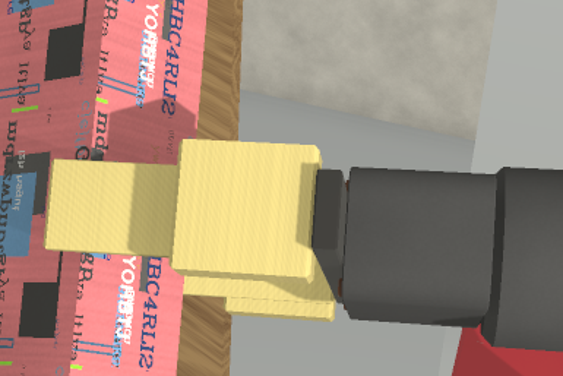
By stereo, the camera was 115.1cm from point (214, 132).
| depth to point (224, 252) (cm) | 24.3 |
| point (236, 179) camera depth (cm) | 24.5 |
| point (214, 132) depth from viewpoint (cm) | 115.1 |
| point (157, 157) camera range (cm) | 27.4 |
